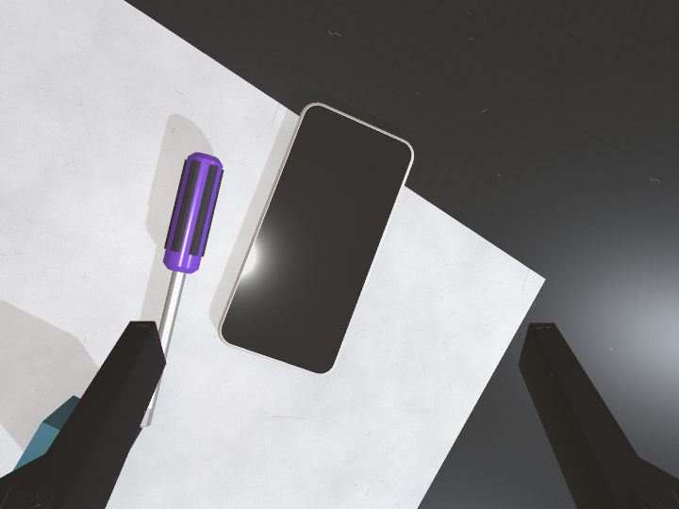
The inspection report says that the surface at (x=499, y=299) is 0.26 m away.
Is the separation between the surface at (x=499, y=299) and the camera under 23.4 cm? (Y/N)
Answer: N.
